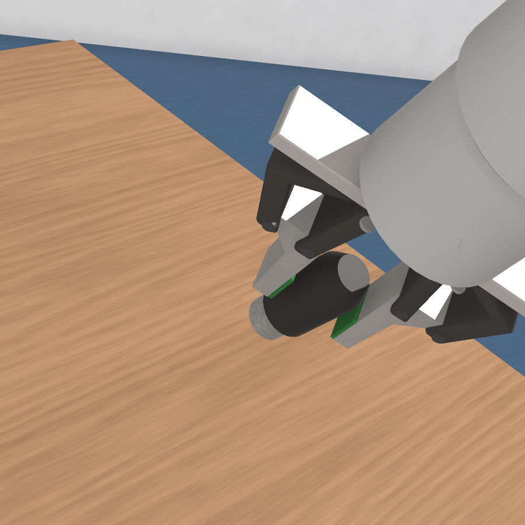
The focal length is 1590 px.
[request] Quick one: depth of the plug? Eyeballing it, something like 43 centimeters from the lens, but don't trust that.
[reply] Around 51.7 centimeters.
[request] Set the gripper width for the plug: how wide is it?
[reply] Around 1.9 centimeters.
